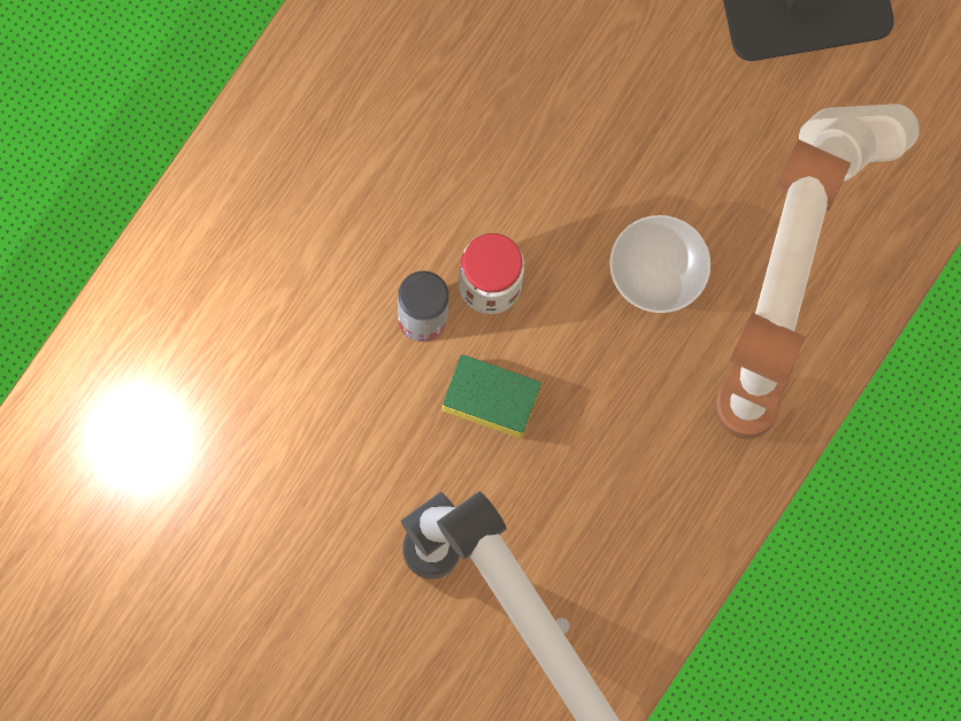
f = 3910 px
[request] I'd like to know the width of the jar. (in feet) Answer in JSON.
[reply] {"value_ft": 0.3}
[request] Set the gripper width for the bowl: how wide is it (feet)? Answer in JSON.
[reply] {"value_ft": 0.4}
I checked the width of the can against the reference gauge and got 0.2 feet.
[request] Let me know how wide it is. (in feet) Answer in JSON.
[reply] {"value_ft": 0.2}
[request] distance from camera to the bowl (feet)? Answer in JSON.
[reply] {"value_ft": 16.2}
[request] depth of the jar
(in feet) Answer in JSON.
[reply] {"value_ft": 15.9}
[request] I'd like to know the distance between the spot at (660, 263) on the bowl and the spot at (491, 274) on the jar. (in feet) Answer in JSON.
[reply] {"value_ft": 0.8}
